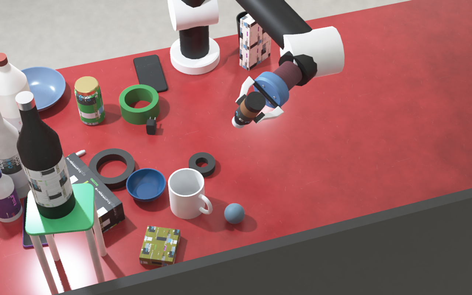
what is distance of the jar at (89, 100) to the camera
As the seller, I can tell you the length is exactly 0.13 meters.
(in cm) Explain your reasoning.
True size = 13.0 cm (given)
Endpoints: (84, 76), (95, 124)
Apparent size = √((95 − 84)² + (124 − 76)²) = 49 px
Focal length ≈ 730 px
Distance = focal length × true size ÷ apparent size = 730 × 13.0 ÷ 49 = 193.7 cm
